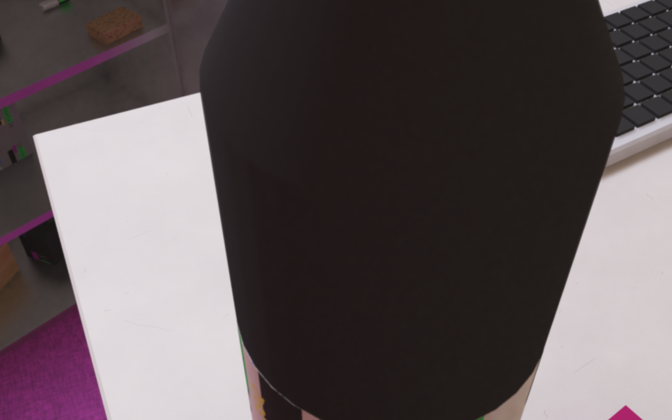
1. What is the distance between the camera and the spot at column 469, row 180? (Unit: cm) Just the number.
12.5
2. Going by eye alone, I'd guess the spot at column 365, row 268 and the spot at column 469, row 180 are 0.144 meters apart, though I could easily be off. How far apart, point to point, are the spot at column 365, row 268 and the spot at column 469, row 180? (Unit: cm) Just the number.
2.7
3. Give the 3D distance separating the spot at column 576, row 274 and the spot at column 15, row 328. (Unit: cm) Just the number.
121.7
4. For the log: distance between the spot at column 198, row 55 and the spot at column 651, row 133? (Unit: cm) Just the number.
90.5
